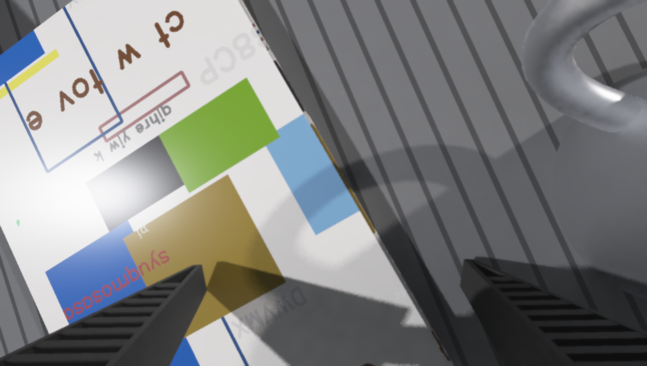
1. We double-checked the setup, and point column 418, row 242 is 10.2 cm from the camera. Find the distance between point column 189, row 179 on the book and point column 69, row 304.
7 cm.
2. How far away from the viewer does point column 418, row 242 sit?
10.2 cm.
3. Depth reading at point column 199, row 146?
10.4 cm.
